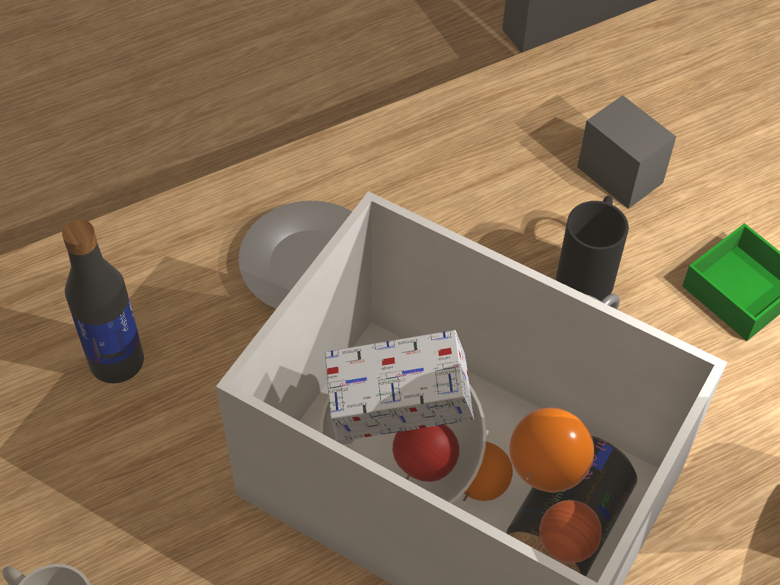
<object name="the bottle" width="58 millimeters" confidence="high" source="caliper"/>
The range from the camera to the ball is 1190 millimeters.
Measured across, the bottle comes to 58 millimeters.
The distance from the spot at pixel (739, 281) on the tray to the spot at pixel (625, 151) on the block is 196 millimeters.
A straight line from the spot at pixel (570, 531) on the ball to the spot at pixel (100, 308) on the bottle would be 506 millimeters long.
